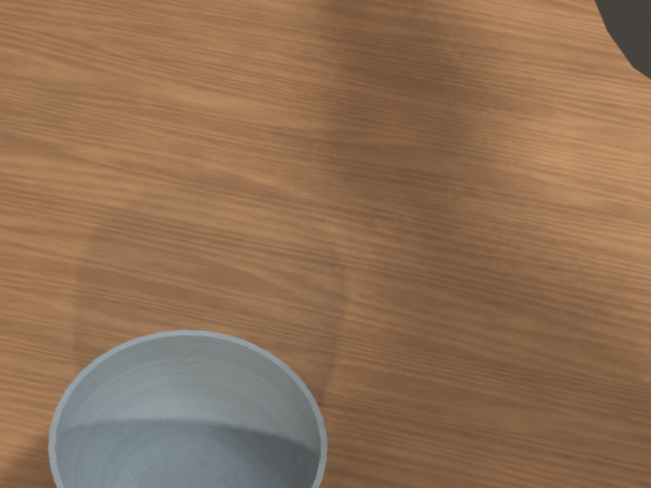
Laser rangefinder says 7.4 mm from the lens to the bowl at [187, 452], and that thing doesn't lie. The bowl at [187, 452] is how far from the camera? About 1192 mm, going by the photo. Is 7.4 mm a typo?
